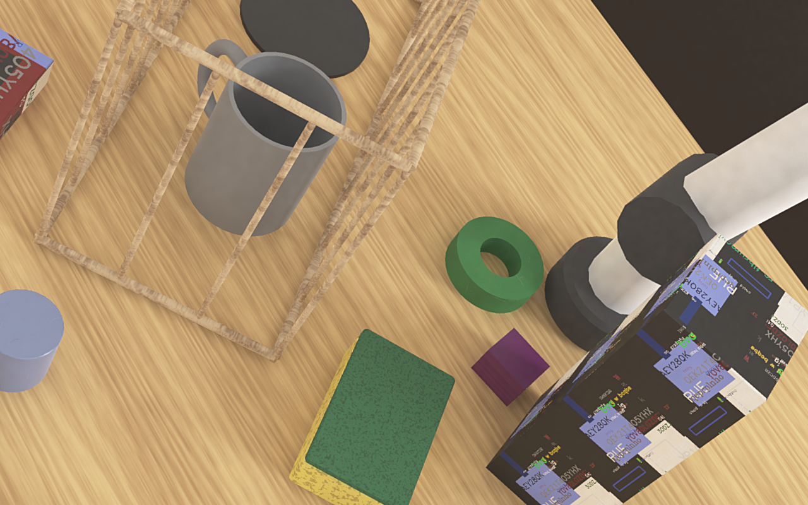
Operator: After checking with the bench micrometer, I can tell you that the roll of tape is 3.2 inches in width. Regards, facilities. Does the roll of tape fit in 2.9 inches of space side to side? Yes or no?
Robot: no
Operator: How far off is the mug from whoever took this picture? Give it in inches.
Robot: 38.8
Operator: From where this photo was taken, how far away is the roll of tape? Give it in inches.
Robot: 43.7
